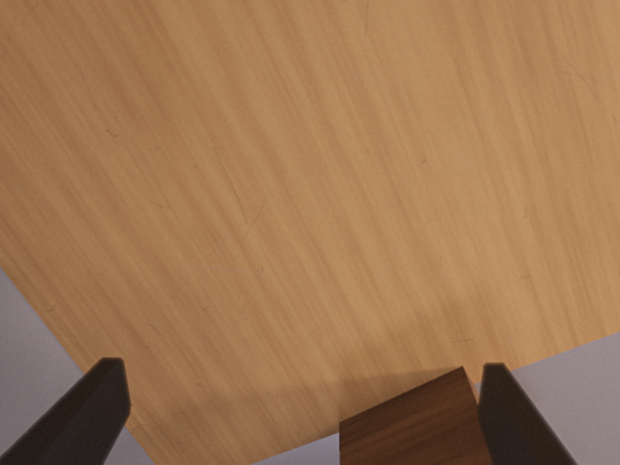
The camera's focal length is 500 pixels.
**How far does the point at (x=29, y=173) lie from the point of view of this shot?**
167 millimeters

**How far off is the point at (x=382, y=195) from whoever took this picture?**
164 millimeters

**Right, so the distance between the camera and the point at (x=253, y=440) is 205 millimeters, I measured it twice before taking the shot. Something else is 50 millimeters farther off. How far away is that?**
255 millimeters

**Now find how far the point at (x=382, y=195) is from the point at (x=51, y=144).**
106 millimeters

